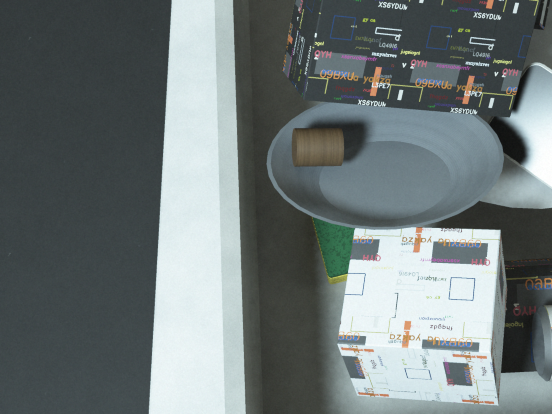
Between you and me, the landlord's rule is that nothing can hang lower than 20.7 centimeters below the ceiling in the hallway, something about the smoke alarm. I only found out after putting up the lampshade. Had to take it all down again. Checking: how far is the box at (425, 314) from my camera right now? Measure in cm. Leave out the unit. 77.3
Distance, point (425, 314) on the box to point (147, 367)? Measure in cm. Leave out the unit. 103
